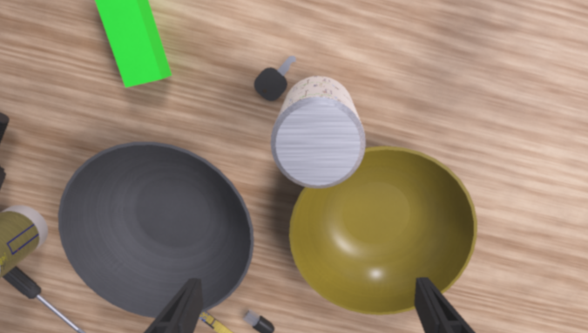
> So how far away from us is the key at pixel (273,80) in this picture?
0.405 m, roughly.
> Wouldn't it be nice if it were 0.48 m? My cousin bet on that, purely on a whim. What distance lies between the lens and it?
I'd say 0.405 m.
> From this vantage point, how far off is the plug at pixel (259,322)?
The depth is 0.482 m.
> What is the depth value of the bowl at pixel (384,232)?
The camera is 0.448 m from the bowl at pixel (384,232).
